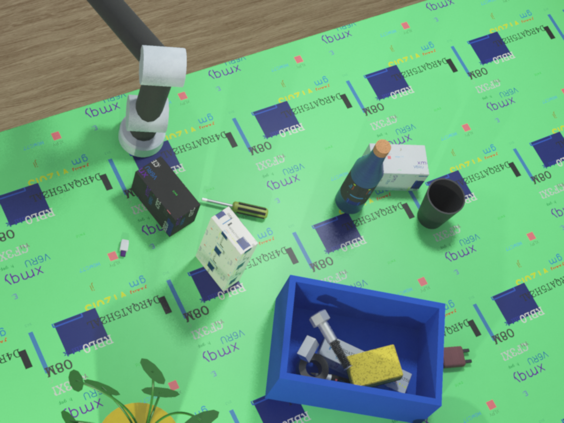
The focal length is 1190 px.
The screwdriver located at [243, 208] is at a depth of 233 cm.
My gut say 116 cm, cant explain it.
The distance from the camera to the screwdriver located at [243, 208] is 233 cm.
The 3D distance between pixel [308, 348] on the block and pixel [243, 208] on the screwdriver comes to 32 cm.
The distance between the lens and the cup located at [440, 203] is 244 cm.
